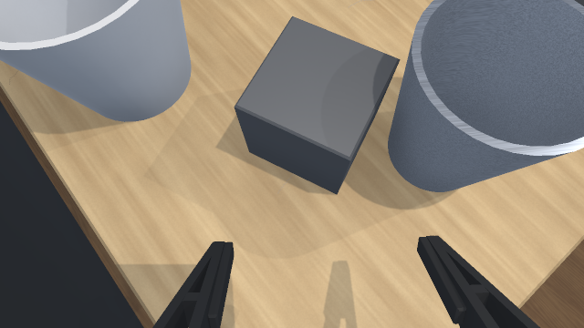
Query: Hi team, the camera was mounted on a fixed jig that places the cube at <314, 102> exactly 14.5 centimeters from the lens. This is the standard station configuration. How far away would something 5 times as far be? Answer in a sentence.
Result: That would be 72.5 centimeters.
